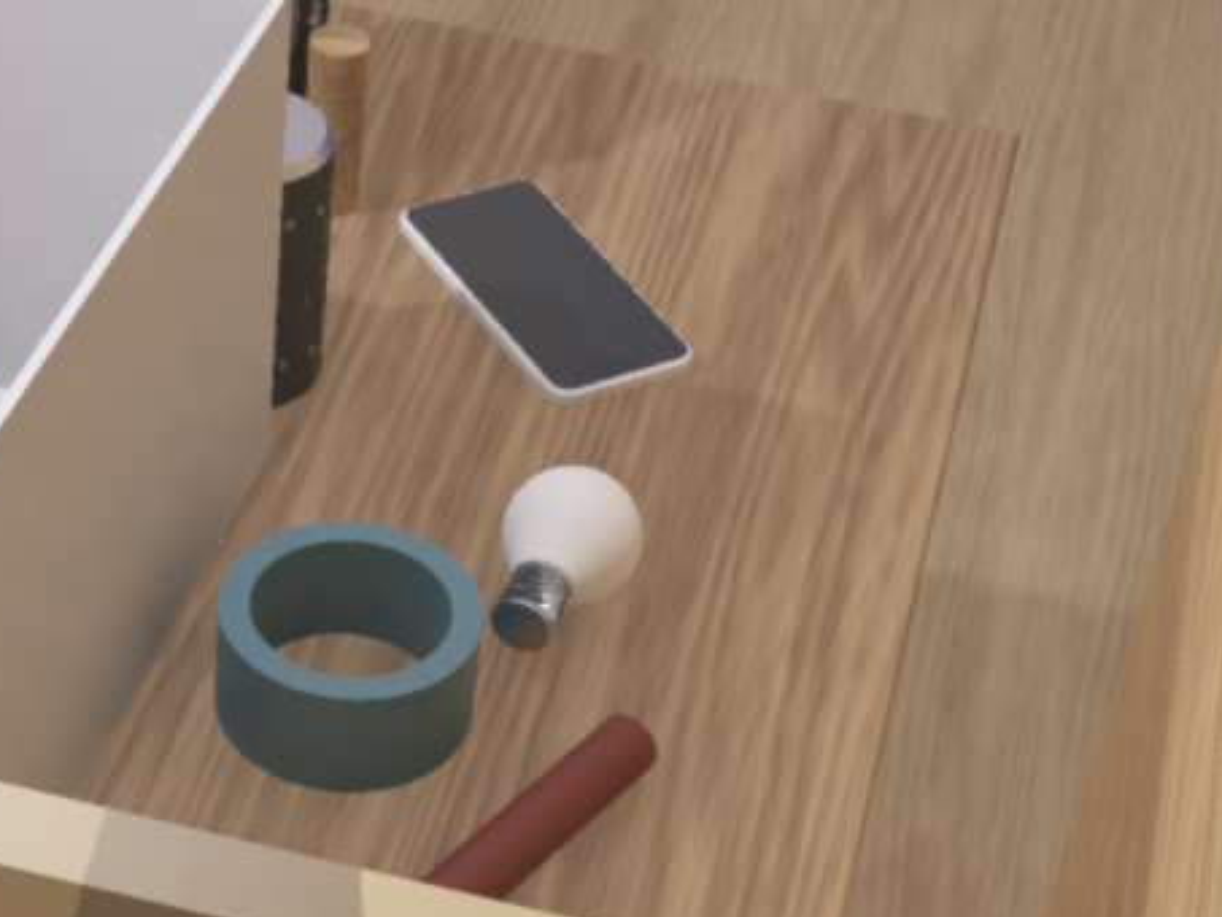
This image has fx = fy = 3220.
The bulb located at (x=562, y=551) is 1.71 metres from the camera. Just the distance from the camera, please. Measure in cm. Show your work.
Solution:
Distance ≈ 171.0 cm, as given
Answer: 171.0 cm
